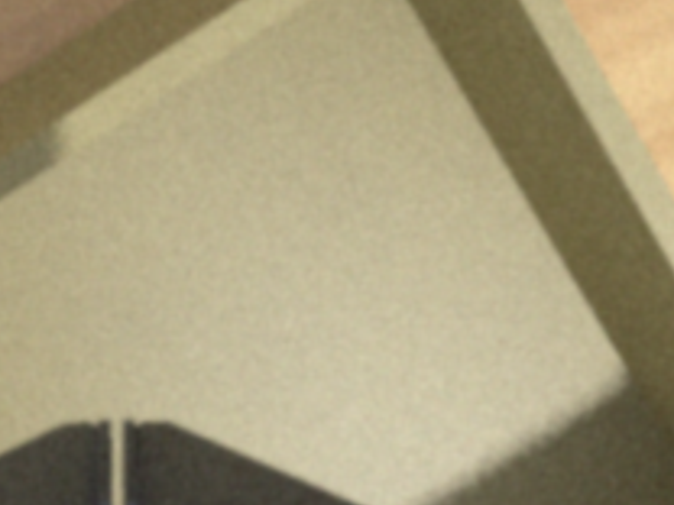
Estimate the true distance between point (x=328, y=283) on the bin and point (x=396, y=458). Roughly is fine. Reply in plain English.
They're about 3 cm apart.
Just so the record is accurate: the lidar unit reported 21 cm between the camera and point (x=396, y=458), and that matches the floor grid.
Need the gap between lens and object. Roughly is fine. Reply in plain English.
According to the information above, 21 cm.
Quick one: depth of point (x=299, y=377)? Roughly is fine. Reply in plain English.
The camera is 20 cm from point (x=299, y=377).
